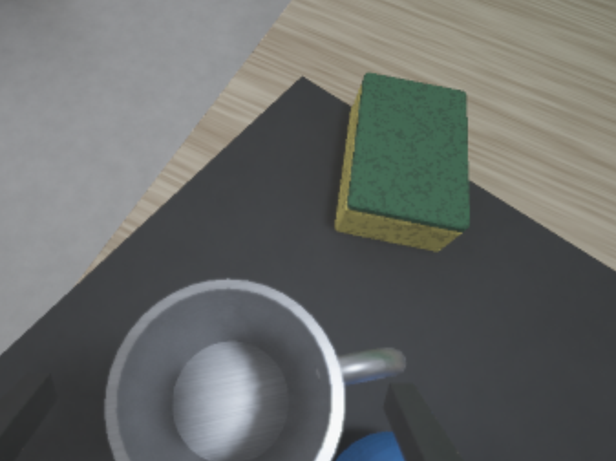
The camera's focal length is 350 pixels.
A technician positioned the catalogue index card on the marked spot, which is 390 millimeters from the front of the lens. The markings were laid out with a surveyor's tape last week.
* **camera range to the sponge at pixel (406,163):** 224 millimeters
